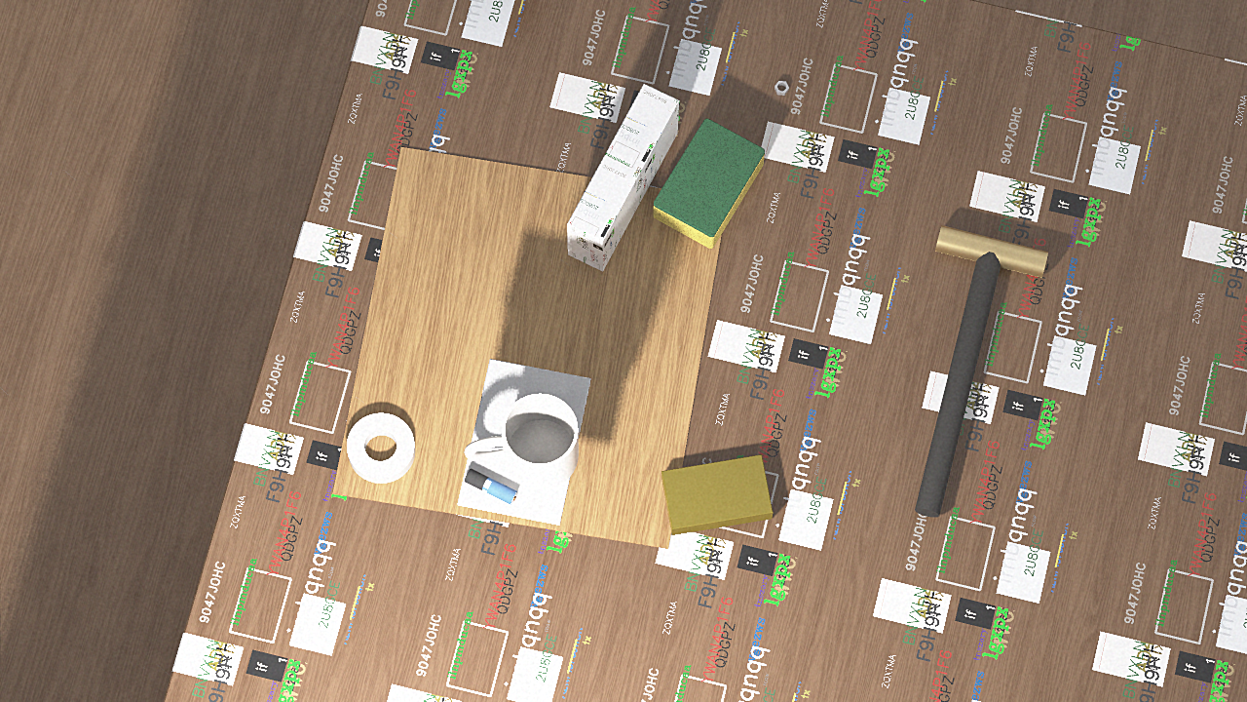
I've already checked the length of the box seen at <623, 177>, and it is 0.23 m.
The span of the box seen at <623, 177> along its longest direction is 0.23 m.
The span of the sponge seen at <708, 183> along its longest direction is 0.14 m.
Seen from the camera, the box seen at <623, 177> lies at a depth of 4.58 m.
